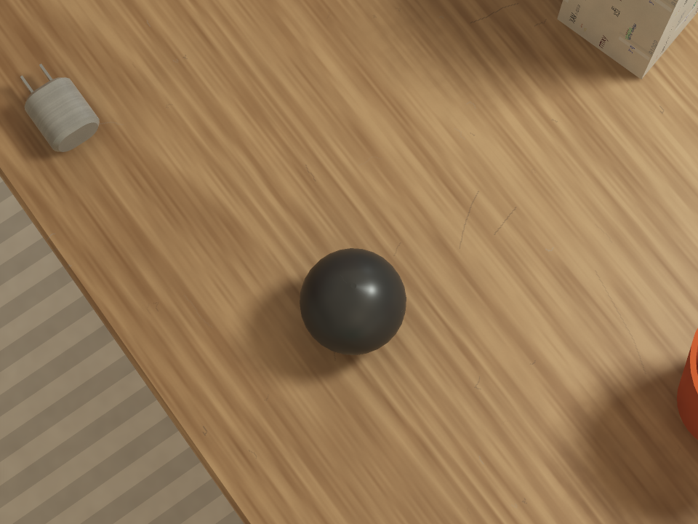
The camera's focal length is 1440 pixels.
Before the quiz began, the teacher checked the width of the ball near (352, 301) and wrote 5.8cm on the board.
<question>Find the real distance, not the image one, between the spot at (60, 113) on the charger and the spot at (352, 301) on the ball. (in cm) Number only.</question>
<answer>21.3</answer>
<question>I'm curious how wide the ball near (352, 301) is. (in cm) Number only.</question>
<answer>5.8</answer>
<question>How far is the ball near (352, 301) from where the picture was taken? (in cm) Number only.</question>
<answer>77.1</answer>
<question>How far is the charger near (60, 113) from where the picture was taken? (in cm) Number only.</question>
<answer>84</answer>
